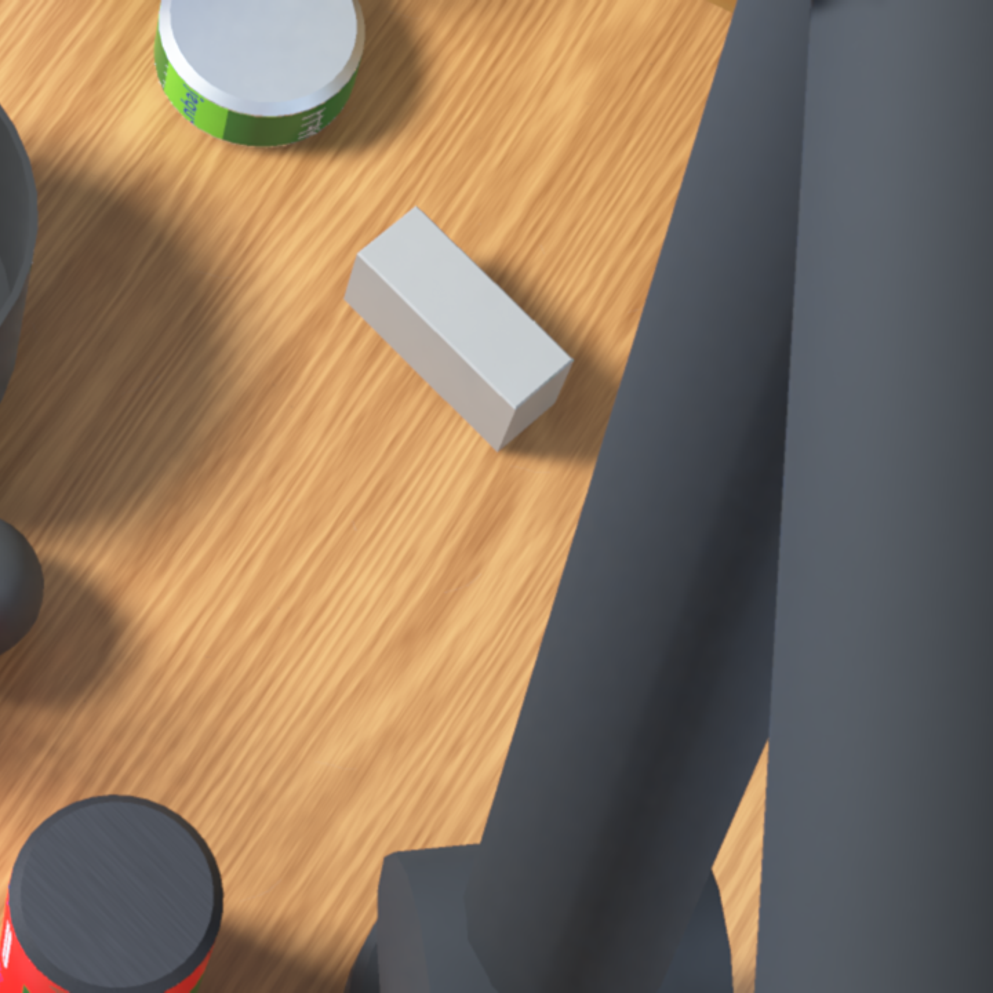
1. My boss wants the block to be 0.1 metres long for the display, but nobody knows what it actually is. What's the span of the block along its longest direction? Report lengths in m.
0.097 metres
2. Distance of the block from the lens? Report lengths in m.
1.364 metres
